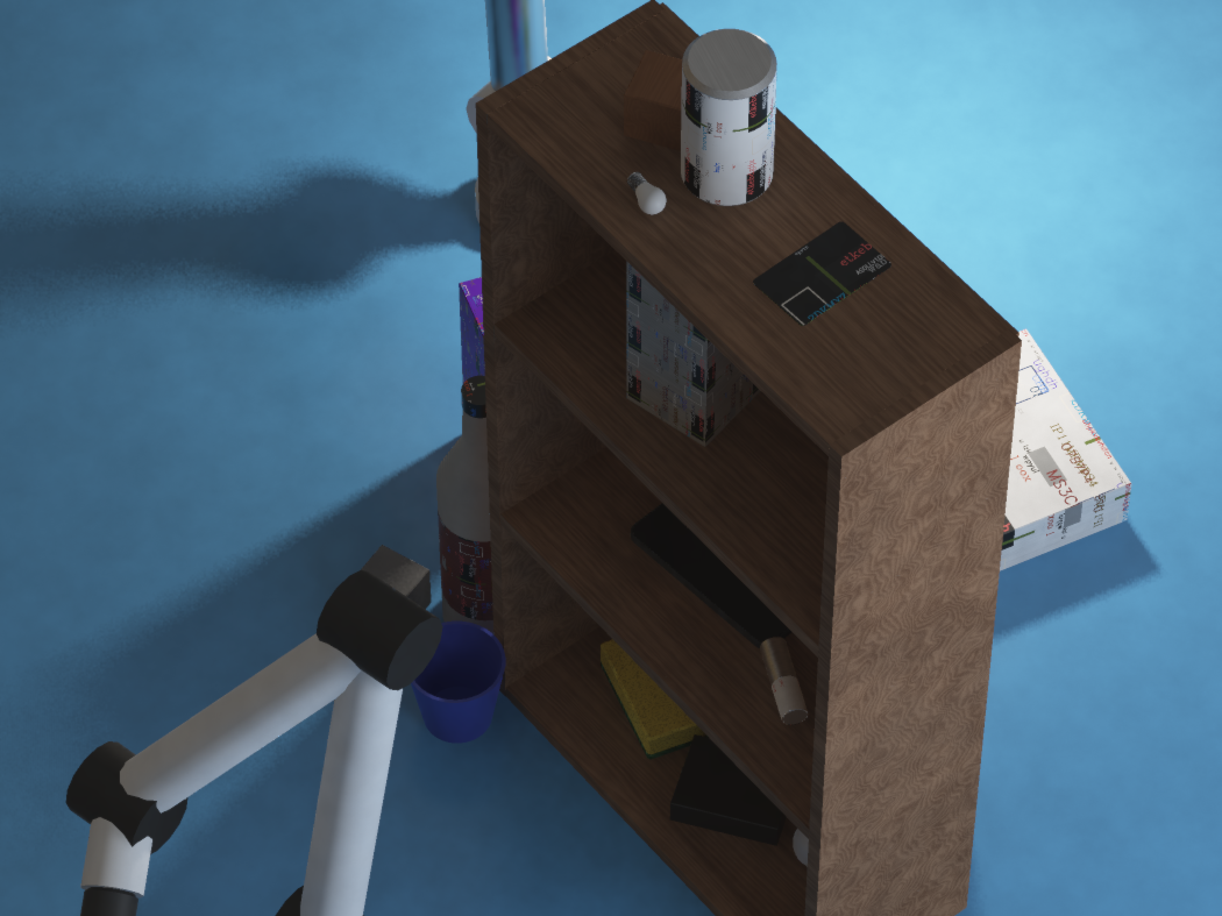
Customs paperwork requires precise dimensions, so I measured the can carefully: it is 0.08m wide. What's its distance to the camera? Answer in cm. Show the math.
Real size = 8.0 cm (given)
Opposite edges: (681, 115), (774, 118)
Size in the image = √((774 − 681)² + (118 − 115)²) = 93 px
Focal length ≈ 5160 px
Distance = focal length × real size / size in the image = 5160 × 8.0 / 93 = 443.9 cm
